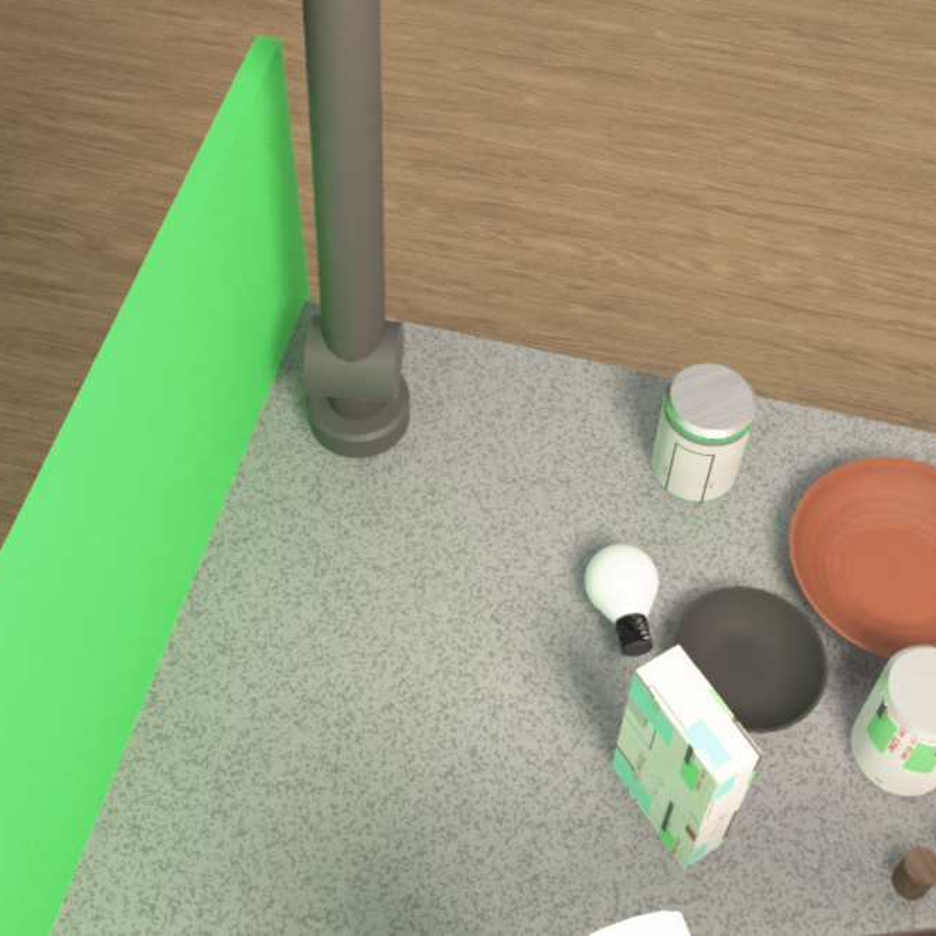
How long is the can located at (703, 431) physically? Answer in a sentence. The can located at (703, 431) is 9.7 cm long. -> It's 9.7 cm long.
